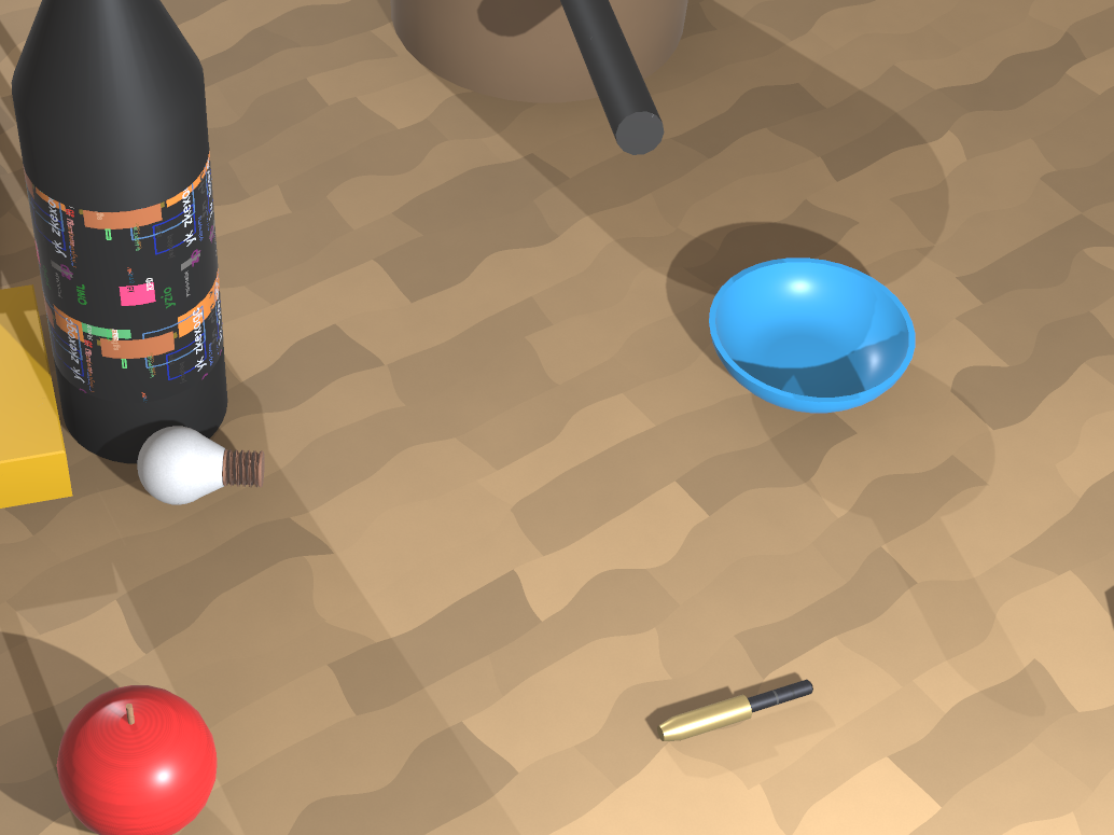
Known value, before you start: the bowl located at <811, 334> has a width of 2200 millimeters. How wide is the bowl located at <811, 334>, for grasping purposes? I think there's been a mix-up: it looks like 95 millimeters, not 2200 millimeters.
